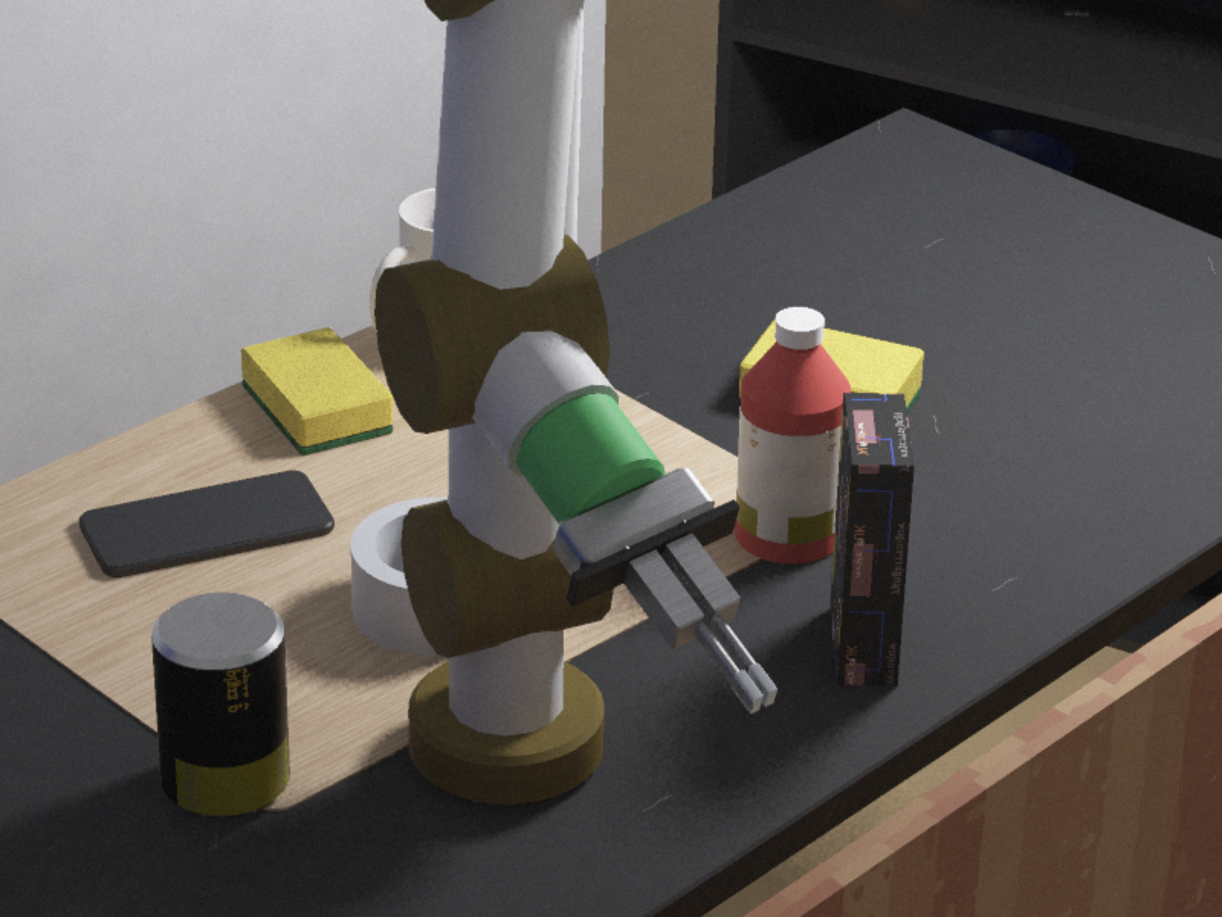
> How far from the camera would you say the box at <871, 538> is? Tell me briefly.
Depth: 2.04 m.
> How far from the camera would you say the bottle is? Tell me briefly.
About 2.16 m from the camera.
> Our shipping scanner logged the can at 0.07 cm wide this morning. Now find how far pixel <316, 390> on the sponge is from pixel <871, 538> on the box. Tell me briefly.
Just about 0.45 m.
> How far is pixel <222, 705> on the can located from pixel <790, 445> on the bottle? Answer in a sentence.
They're about 0.43 m apart.
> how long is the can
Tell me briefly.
0.13 m.
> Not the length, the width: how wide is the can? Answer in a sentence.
That 0.07 cm doesn't fit this picture. I'd estimate 0.07 m.
